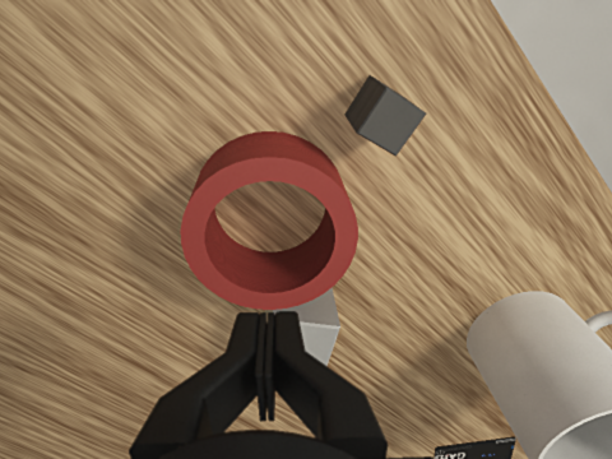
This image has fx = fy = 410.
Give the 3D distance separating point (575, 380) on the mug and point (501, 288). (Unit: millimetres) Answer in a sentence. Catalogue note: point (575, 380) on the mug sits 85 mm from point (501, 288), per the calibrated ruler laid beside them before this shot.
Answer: The segment joining point (575, 380) on the mug and point (501, 288) has a length of 85 mm.
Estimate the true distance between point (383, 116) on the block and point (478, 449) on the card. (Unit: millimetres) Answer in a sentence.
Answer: A straight line from point (383, 116) on the block to point (478, 449) on the card would be 397 mm long.
